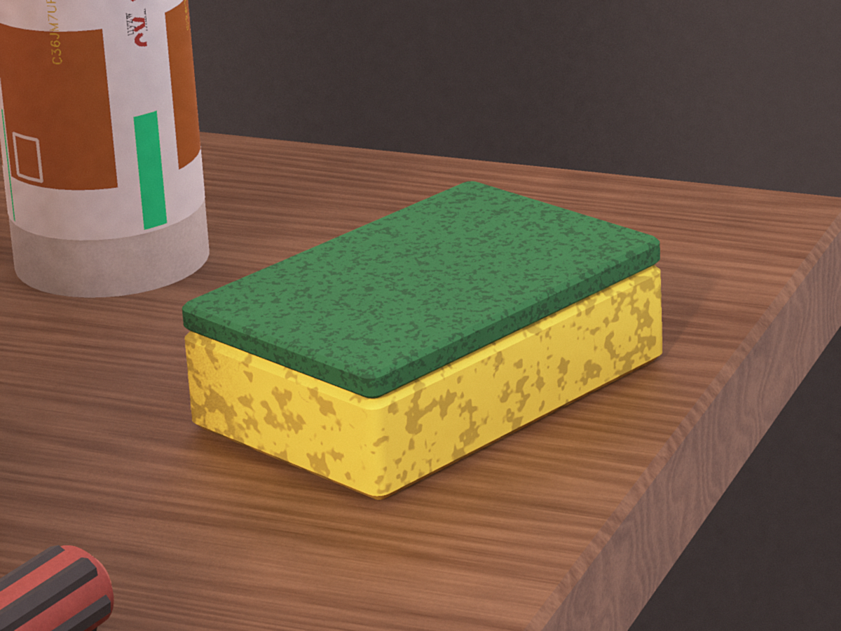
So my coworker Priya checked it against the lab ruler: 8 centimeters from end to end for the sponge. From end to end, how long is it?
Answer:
8 centimeters.
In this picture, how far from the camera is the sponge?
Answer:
Around 49 centimeters.
